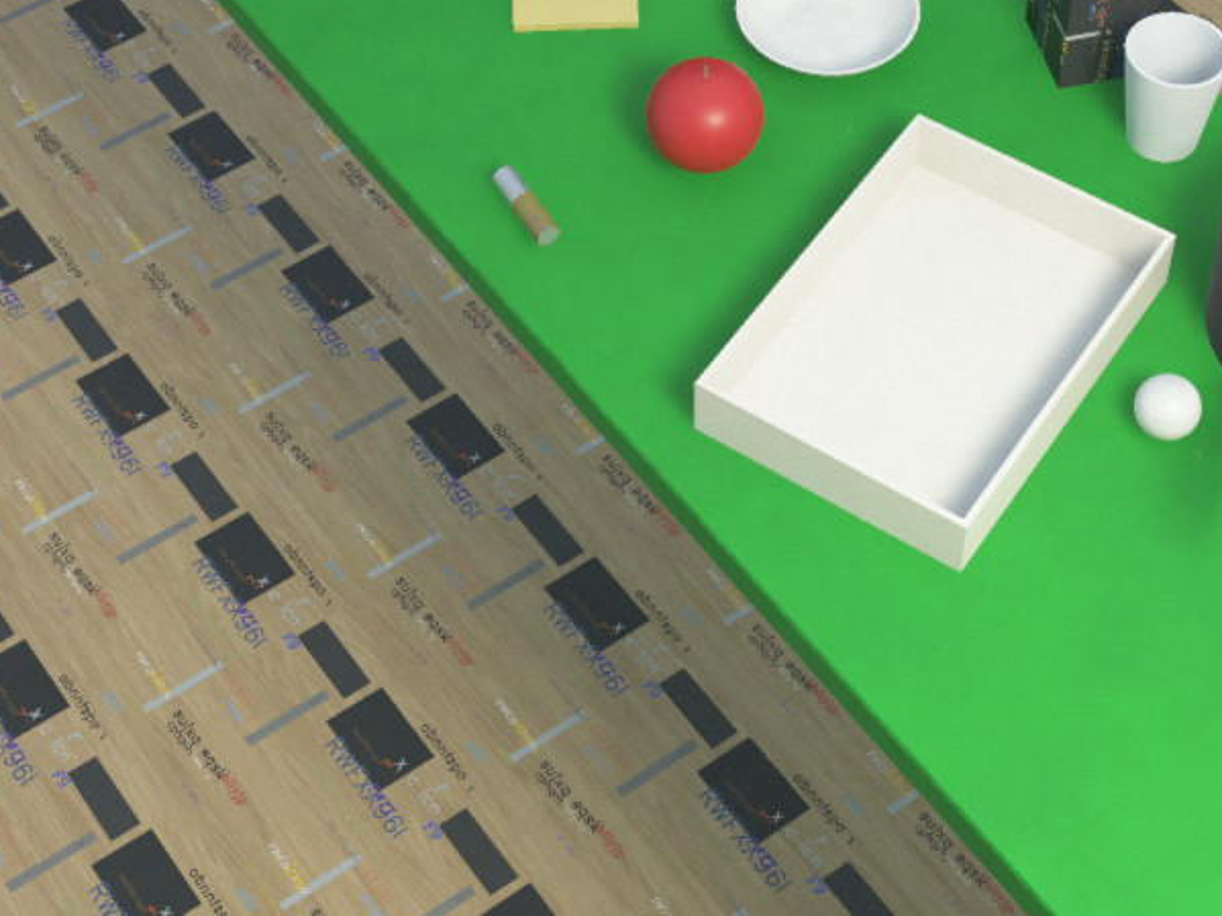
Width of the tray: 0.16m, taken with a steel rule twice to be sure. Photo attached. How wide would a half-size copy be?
That comes to 0.08m.
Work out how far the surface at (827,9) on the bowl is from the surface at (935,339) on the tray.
It comes to 0.24m.
